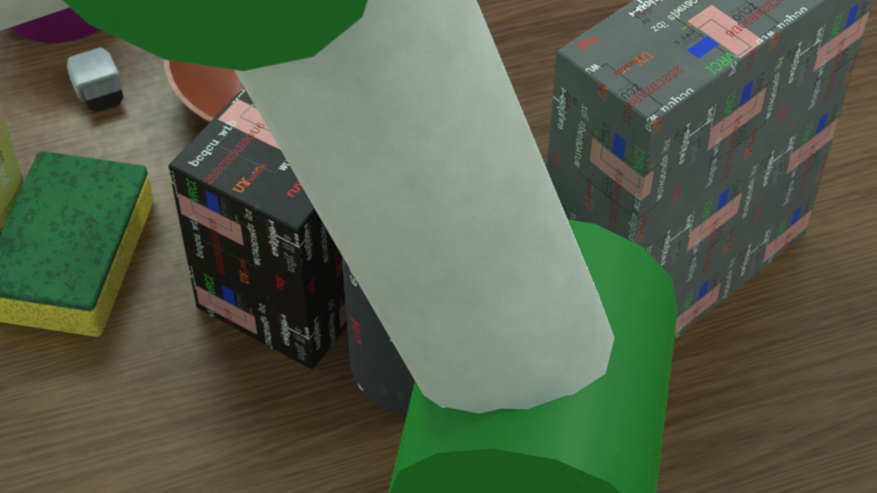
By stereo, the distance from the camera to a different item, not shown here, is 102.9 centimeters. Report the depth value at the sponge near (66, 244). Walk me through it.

Real span ≈ 7.0 cm
Endpoints: (7, 219), (127, 266)
Apparent span = √((127 - 7)² + (266 - 219)²) = 129 px
Focal length ≈ 1580 px
Depth = focal length × real span / apparent span = 1580 × 7.0 / 129 = 85.7 cm
